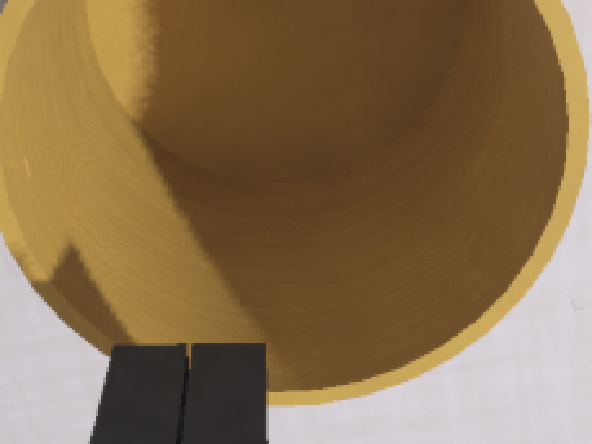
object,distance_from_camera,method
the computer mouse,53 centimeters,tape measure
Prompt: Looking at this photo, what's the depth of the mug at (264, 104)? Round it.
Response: about 23 centimeters

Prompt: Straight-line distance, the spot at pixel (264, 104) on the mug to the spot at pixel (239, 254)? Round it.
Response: about 4 centimeters

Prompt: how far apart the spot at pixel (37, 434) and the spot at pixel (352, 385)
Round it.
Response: about 14 centimeters

